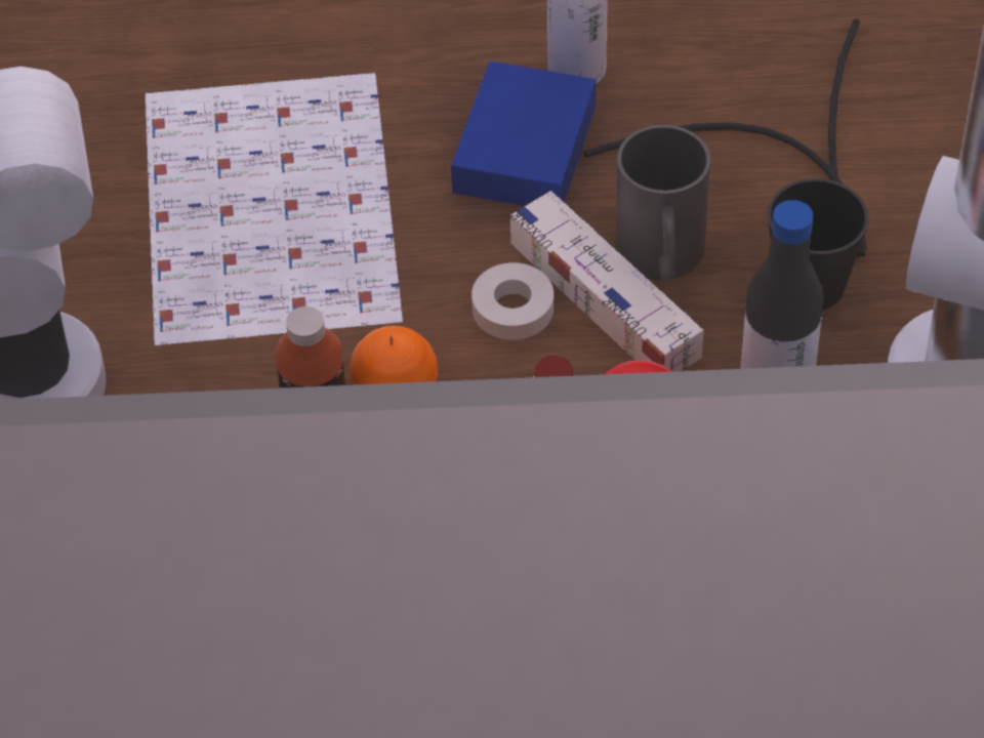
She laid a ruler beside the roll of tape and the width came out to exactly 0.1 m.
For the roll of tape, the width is 0.1 m.
